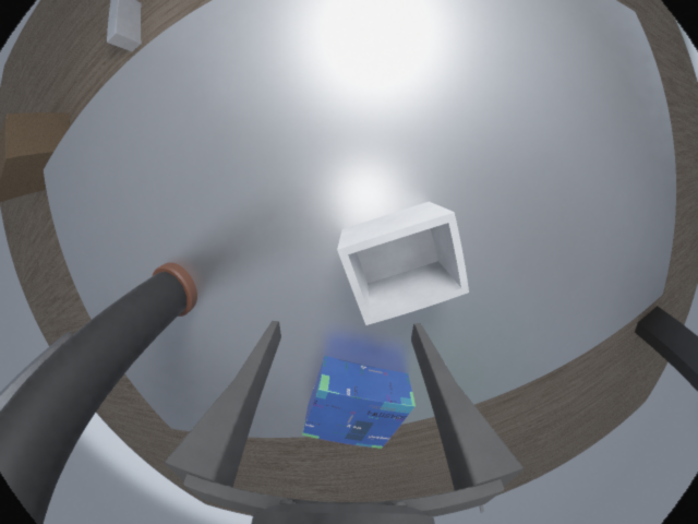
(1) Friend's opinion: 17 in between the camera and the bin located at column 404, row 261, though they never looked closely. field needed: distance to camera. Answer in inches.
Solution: 12.6
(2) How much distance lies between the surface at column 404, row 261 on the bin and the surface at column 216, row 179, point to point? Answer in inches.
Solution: 10.7
